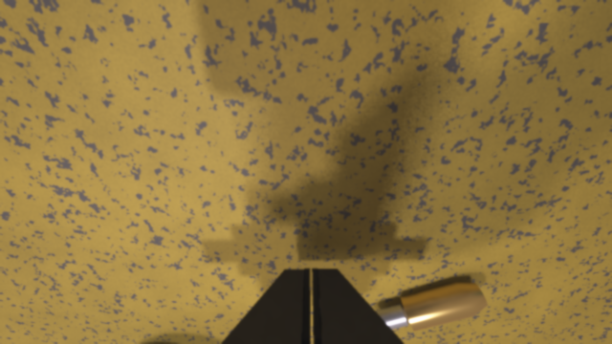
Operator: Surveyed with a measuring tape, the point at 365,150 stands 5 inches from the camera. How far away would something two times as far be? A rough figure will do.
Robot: Going by the figure you gave, it's 10 inches.
